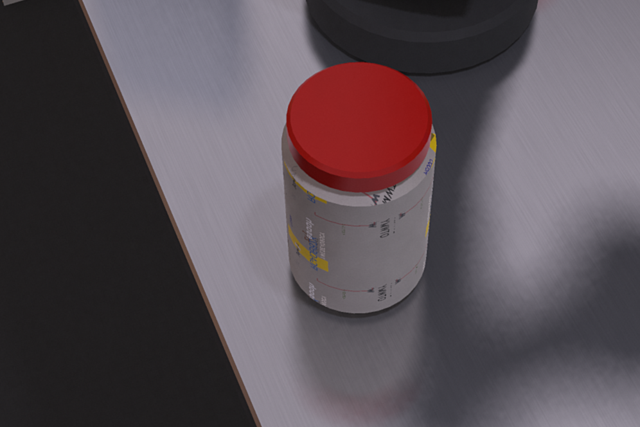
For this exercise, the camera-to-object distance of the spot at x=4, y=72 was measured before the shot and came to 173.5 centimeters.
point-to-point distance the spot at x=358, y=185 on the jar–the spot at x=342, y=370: 12.1 centimeters
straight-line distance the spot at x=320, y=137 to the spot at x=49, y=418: 93.6 centimeters
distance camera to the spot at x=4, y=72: 173.5 centimeters
